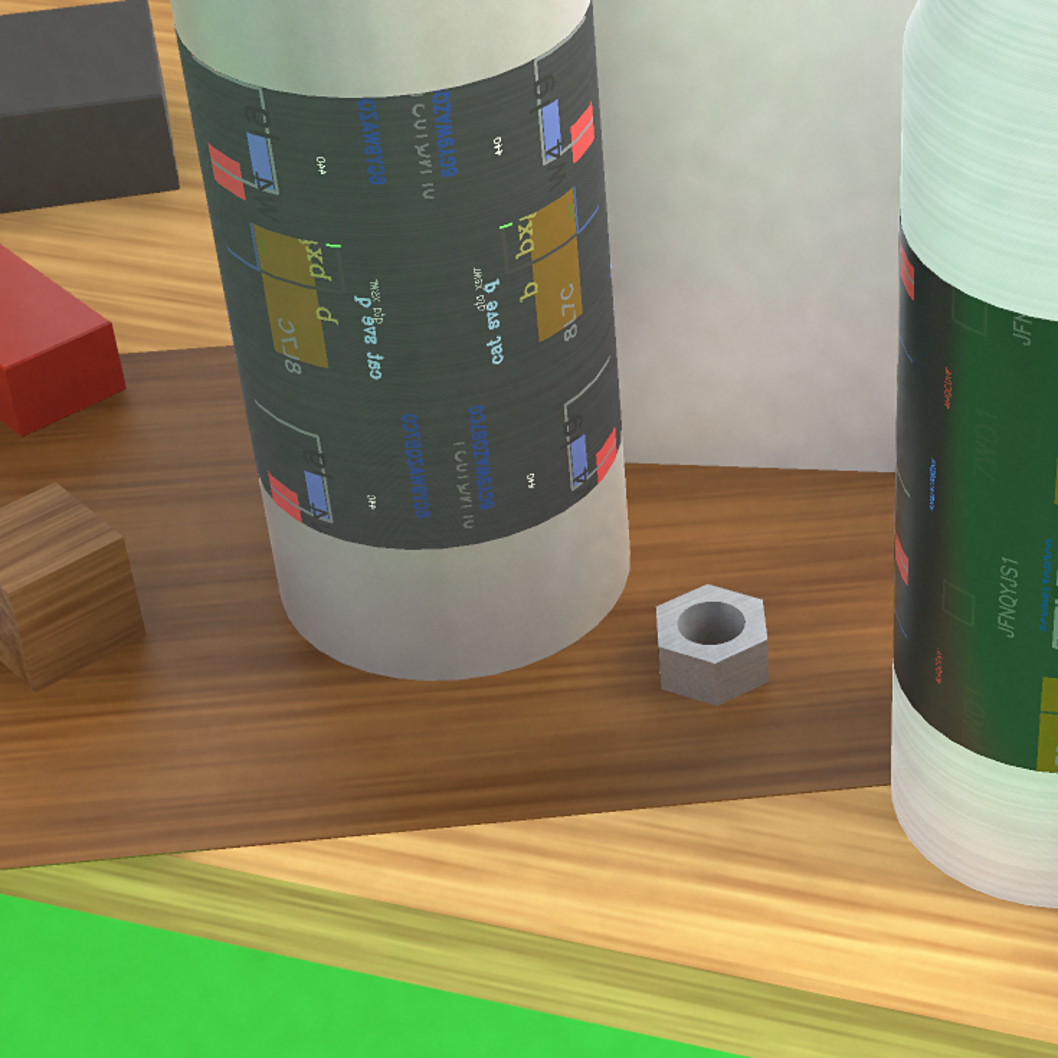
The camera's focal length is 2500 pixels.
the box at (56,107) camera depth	750 mm
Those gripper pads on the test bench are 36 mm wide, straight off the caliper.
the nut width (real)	25 mm
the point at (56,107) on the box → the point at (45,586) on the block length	227 mm
